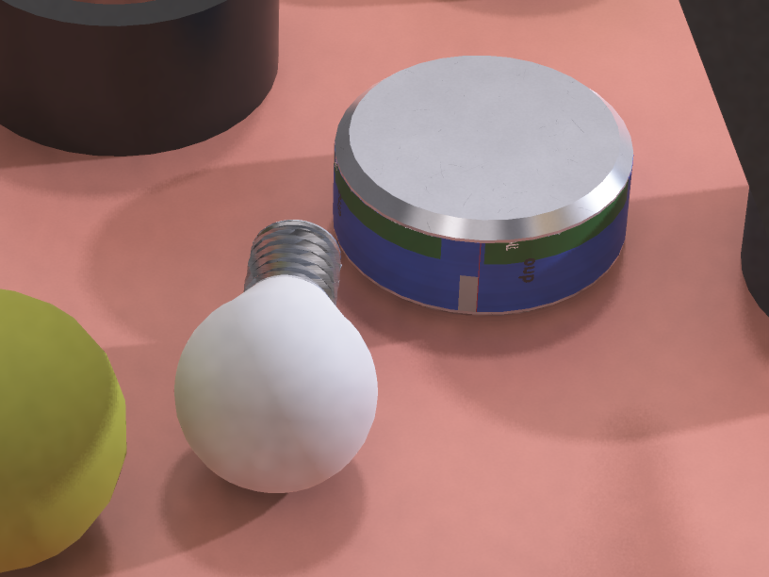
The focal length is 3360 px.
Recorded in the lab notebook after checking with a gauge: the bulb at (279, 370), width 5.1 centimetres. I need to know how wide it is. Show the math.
True size = 5.1 cm, as given
No estimate is needed, so the answer is 5.1 cm.
